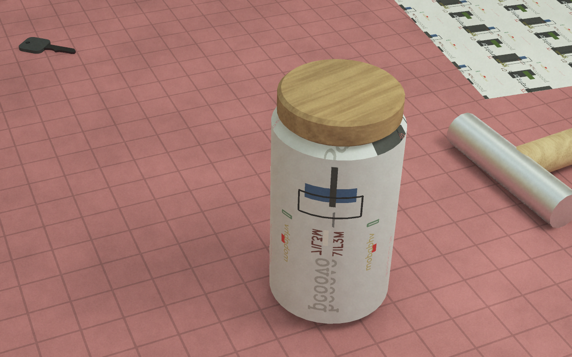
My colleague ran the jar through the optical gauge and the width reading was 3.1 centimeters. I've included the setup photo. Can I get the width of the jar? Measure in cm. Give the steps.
Physical size ≈ 3.1 cm (from the question)
No estimate is needed, so the answer is 3.1 cm.
